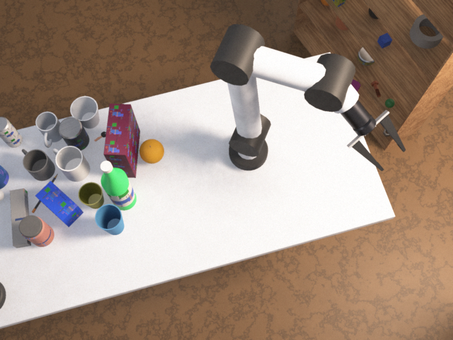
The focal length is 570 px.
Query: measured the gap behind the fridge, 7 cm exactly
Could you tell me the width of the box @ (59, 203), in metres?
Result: 0.06 meters.
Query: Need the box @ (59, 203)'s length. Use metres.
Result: 0.14 meters.
